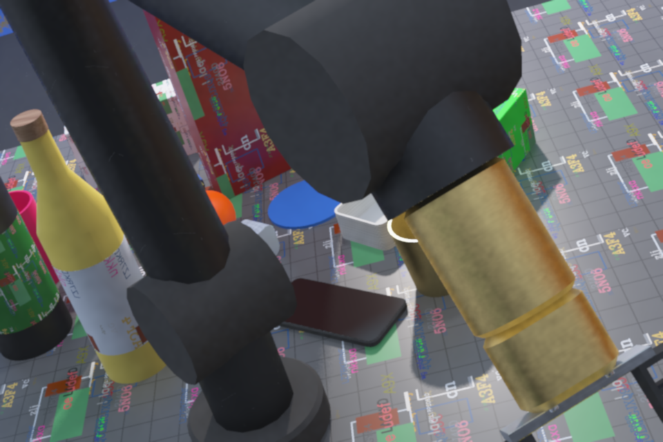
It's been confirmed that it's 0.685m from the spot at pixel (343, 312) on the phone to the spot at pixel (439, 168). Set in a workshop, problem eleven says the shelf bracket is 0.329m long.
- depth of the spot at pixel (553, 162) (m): 1.444
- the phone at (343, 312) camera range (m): 1.287
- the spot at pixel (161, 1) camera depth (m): 0.729
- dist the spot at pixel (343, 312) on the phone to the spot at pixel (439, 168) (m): 0.685
